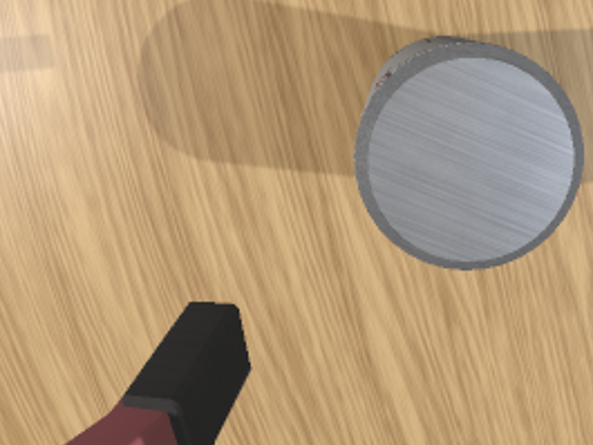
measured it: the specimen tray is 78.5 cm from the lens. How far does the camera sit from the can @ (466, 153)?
20.2 cm or so.
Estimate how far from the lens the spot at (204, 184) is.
Estimated at 34.1 cm.
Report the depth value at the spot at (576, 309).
Around 33.5 cm.
